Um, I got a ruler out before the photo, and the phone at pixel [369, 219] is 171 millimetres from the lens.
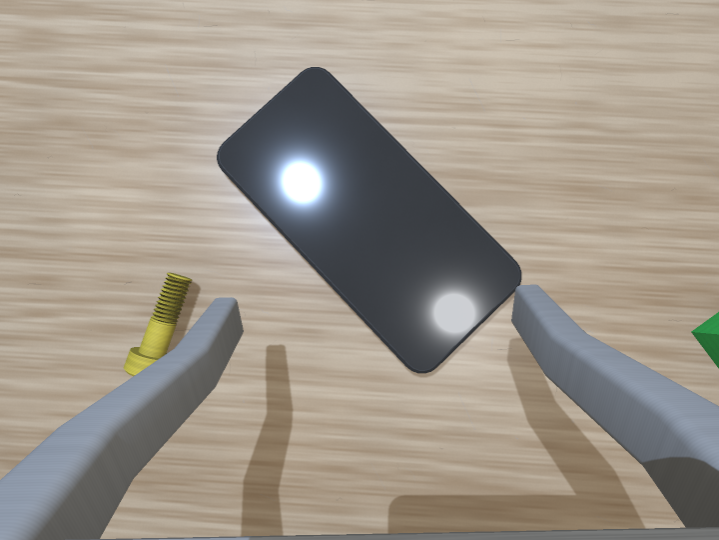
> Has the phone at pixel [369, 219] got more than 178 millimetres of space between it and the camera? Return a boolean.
false
